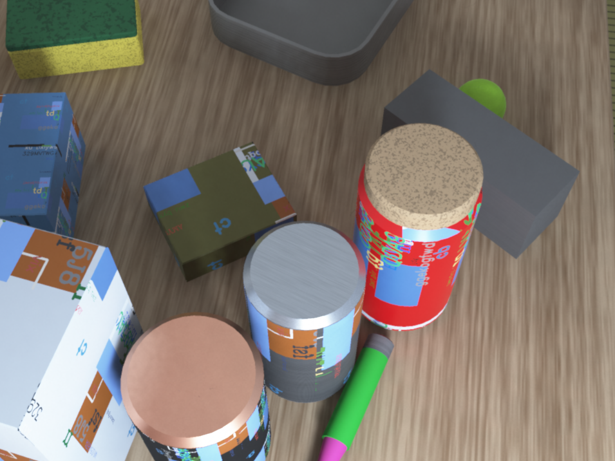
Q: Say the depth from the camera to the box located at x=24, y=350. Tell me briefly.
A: About 14.4 in.
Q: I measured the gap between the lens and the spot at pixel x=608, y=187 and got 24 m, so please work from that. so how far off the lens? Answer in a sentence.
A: It looks closer to 24.1 in, so I'd double-check that 24 m.
